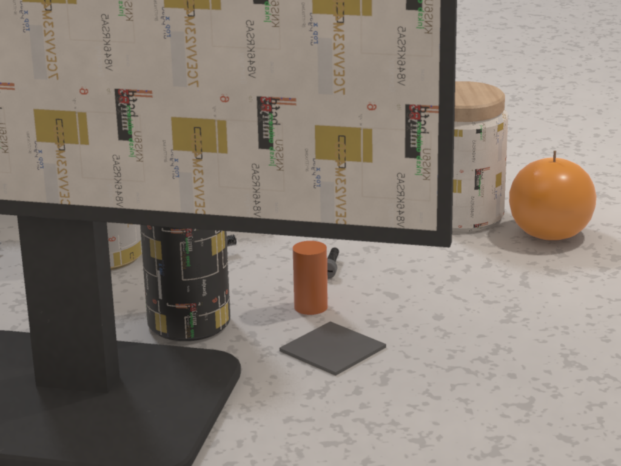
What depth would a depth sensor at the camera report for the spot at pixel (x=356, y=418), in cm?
About 101.2 cm

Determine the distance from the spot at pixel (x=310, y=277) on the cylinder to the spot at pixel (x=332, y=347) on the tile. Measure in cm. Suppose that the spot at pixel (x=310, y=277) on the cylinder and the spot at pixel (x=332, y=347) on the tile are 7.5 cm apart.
7.5 cm

